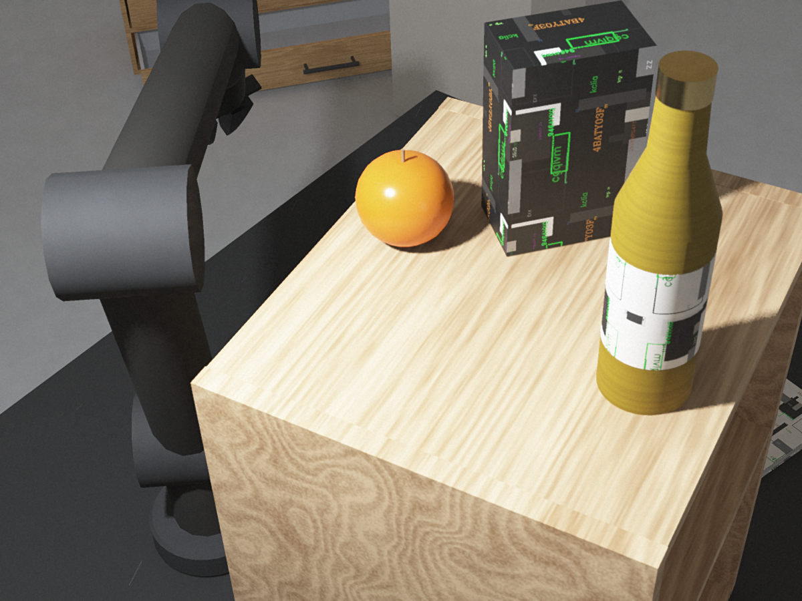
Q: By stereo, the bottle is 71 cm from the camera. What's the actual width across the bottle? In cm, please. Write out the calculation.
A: Depth ≈ 71.0 cm (your figure)
Edge pixels: (612, 223), (718, 241)
Size in the image = √((718 - 612)² + (241 - 223)²) = 108 px
Focal length ≈ 1280 px
Physical size = depth × size in the image / focal length = 71.0 × 108 / 1280 = 6.0 cm
